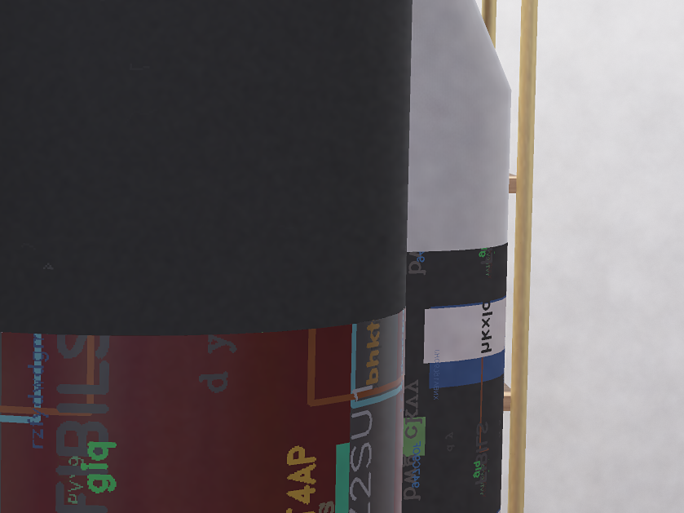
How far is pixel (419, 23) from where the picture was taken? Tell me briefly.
The depth is 0.484 m.

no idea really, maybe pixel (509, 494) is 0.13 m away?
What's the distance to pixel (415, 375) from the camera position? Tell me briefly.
The depth is 0.484 m.

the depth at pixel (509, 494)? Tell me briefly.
Its depth is about 2.018 m.

